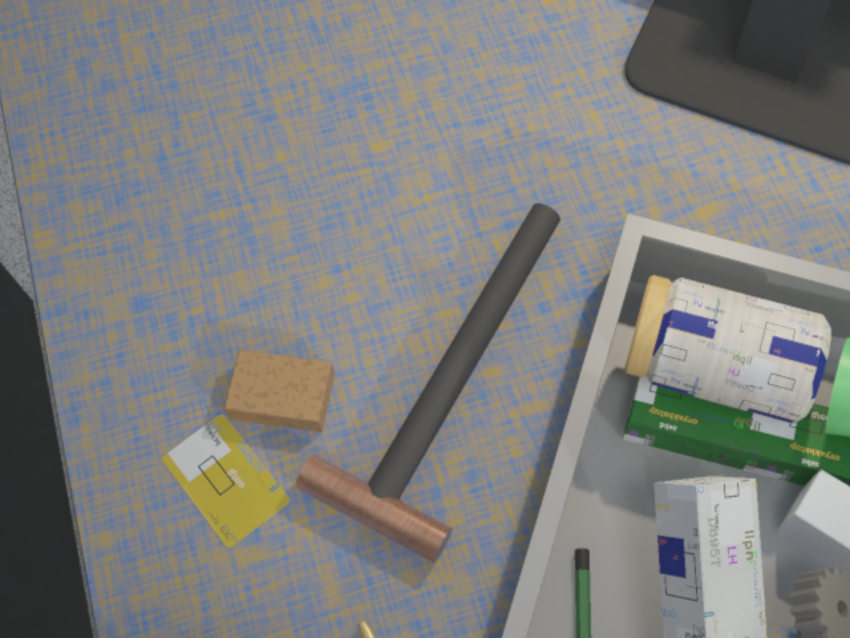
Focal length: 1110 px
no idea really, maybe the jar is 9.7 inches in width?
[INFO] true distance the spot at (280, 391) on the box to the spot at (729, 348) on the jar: 12.4 inches
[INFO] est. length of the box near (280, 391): 2.8 inches
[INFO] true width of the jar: 2.9 inches
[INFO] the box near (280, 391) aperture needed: 1.9 inches
